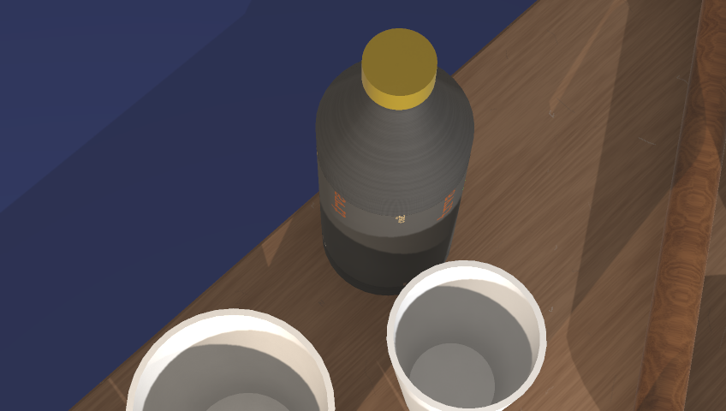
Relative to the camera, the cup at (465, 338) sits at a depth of 27 inches.
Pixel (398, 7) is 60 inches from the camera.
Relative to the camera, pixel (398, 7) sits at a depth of 60 inches.
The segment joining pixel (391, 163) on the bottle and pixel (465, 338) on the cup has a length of 6 inches.
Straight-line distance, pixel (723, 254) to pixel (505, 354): 6 inches.
